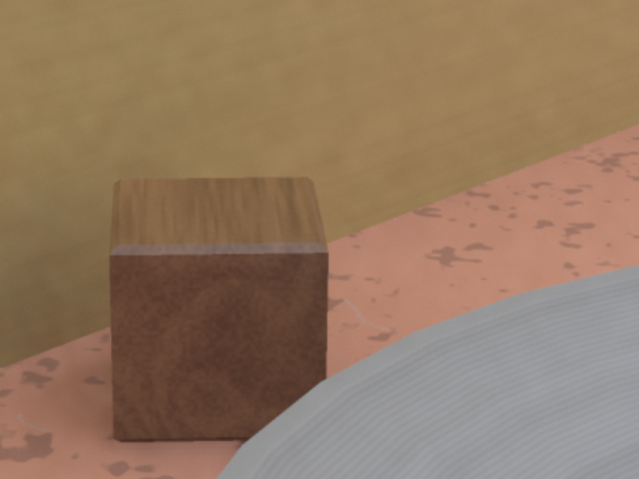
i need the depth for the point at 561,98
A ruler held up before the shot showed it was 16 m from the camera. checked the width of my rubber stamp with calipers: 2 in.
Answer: About 16 in, going by the photo. Is 16 m a typo?
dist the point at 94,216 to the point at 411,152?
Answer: Looks like 3.1 in.
